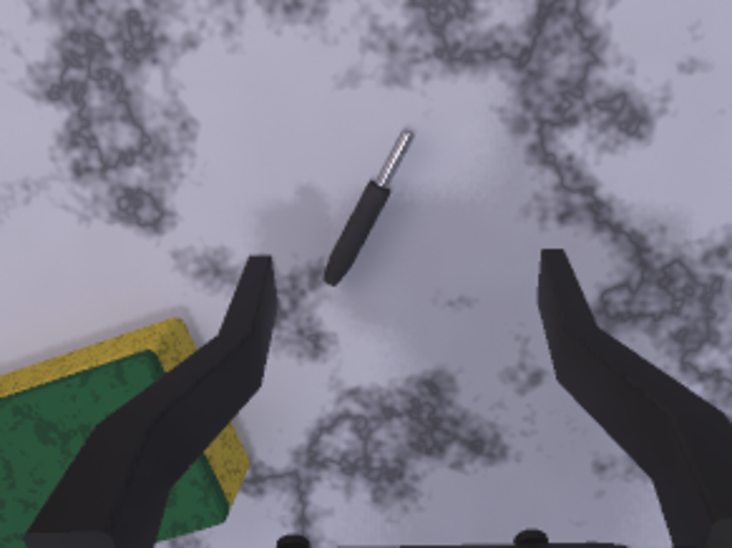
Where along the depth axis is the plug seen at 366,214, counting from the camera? Maybe 210 millimeters.
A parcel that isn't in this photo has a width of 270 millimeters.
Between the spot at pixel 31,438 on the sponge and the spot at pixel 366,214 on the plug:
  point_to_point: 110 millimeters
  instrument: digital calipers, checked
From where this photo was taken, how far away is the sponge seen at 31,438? The camera is 215 millimeters from the sponge seen at 31,438.
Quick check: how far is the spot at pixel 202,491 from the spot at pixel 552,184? Straight line: 128 millimeters.
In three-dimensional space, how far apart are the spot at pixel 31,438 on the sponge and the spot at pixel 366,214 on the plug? 110 millimeters
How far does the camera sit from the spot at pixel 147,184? It's 214 millimeters away.
